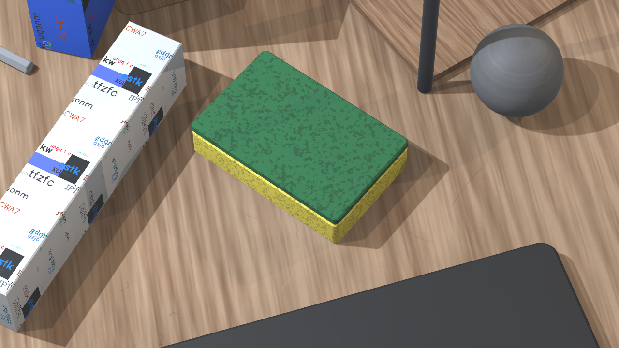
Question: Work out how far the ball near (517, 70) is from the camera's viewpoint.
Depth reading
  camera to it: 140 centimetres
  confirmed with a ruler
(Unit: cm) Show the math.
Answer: Depth ~ 140.0 cm (given)
There's nothing to calculate: the depth is 140.0 cm.
